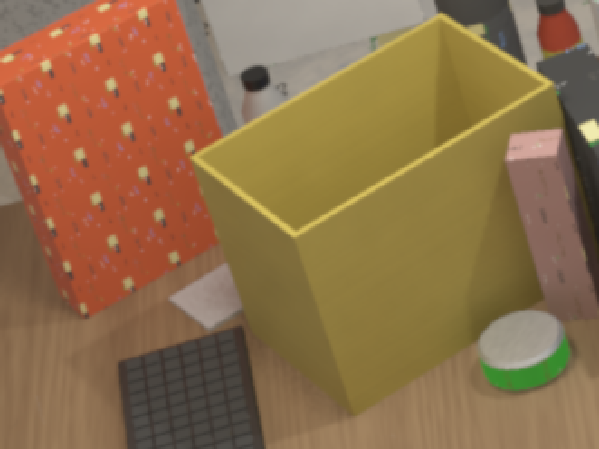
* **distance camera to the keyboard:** 312 cm
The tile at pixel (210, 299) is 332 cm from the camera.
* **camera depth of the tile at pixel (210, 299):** 332 cm
